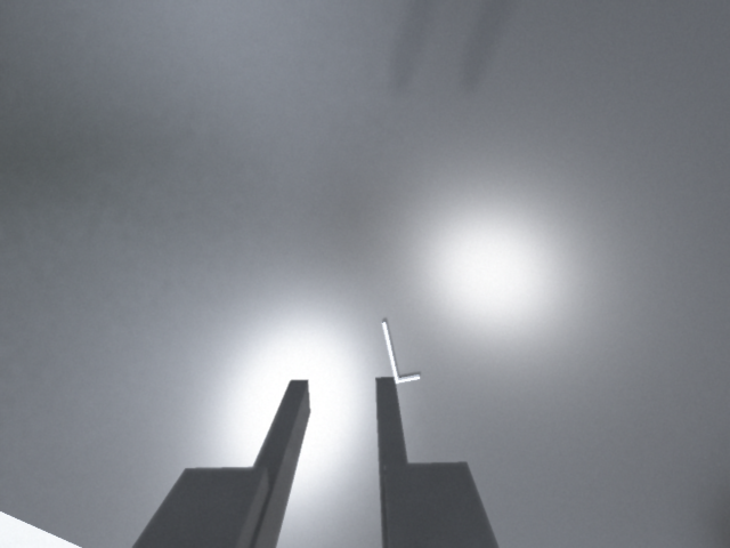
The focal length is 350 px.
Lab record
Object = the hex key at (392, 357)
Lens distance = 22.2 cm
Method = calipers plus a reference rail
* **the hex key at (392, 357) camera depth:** 22.2 cm
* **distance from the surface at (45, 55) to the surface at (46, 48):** 0.3 cm
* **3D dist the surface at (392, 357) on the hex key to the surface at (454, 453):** 8.8 cm
